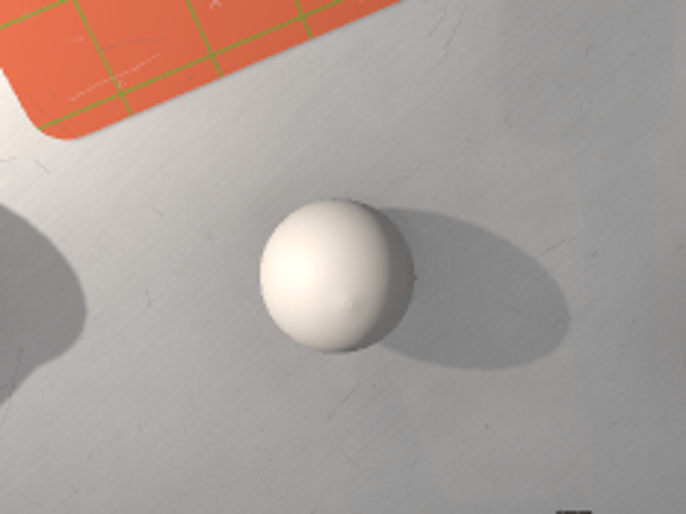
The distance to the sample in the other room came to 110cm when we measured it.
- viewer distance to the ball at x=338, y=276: 24cm.
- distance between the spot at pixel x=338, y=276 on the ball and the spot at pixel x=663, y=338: 12cm.
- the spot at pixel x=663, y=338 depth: 30cm.
